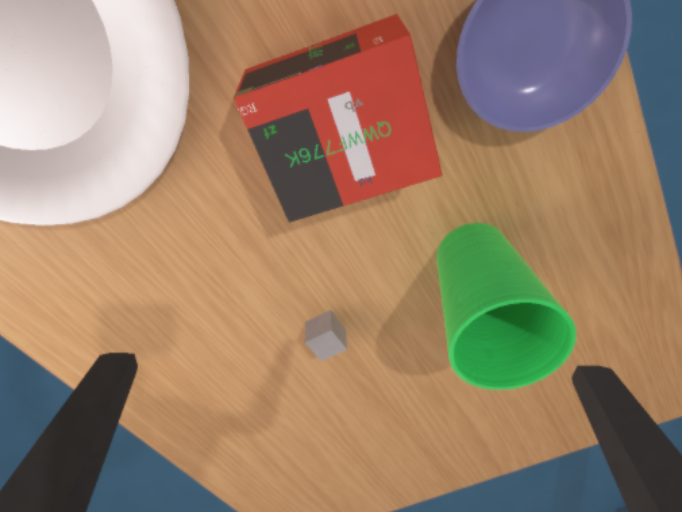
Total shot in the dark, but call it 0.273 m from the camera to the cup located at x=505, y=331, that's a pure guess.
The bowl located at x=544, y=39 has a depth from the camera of 0.341 m.
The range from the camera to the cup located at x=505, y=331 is 0.399 m.
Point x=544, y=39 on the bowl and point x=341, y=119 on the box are 0.147 m apart.
